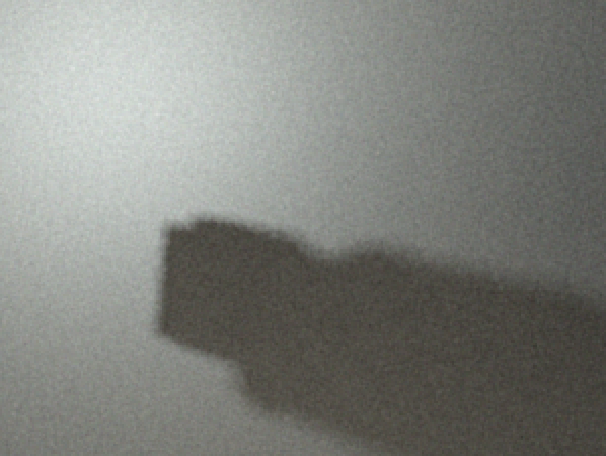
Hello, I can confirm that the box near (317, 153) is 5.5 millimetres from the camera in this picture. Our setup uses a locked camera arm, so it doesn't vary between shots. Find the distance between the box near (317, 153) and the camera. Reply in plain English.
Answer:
That 5.5 millimetres doesn't fit this picture. I'd estimate 138 millimetres.
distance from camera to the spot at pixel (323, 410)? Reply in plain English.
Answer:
It's 150 millimetres away.
